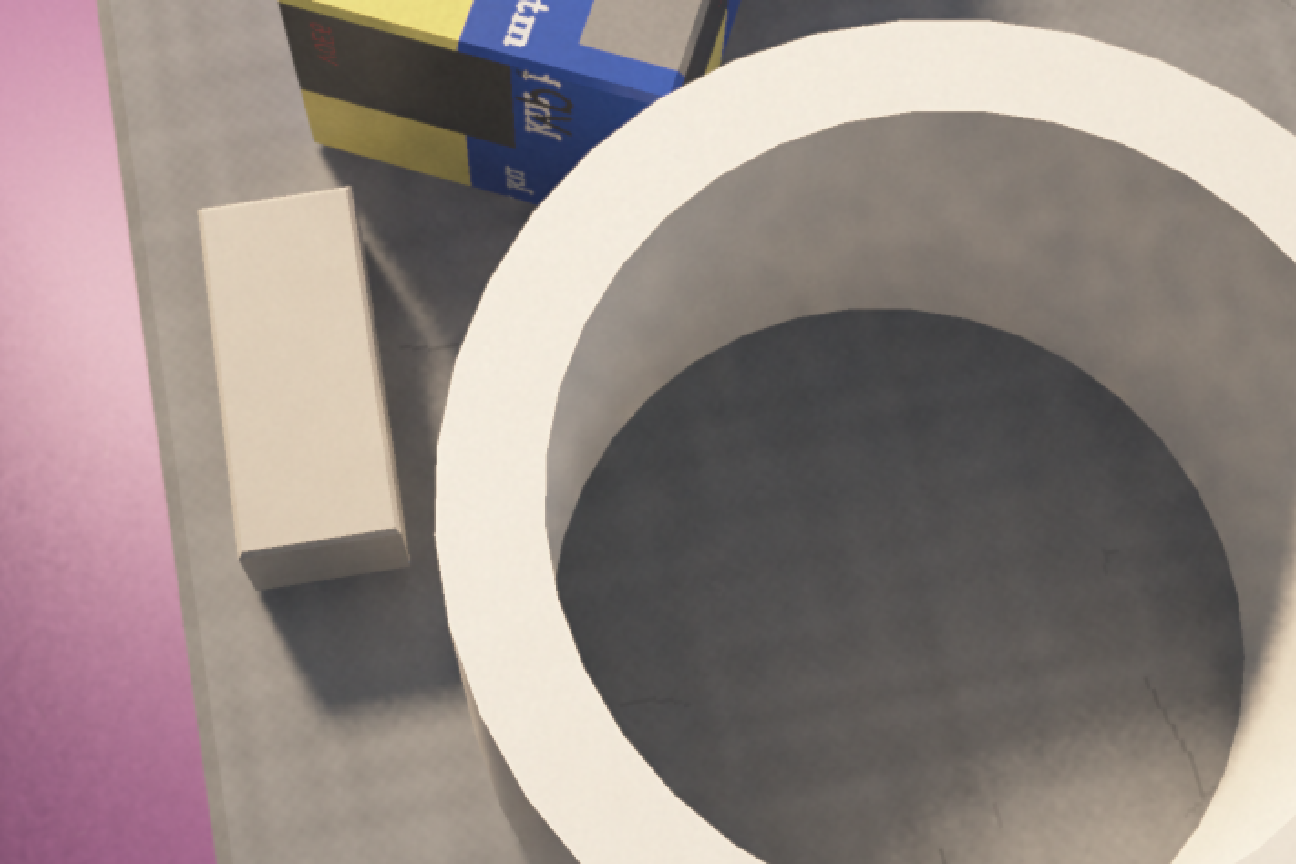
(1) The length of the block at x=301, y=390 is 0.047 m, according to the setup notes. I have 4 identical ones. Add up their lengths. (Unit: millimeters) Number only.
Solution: 188
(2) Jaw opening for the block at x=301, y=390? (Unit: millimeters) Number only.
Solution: 19
